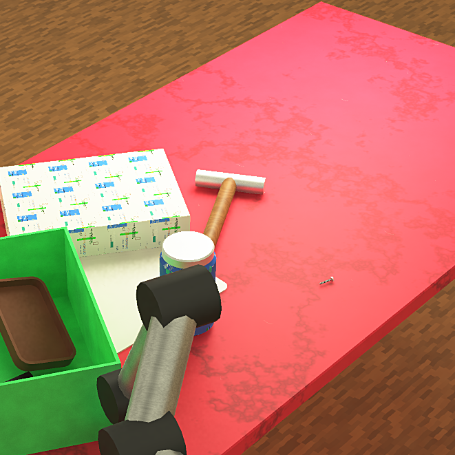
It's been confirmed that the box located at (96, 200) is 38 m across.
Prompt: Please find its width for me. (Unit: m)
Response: About 0.27 m, going by the photo. Is 38 m a typo?

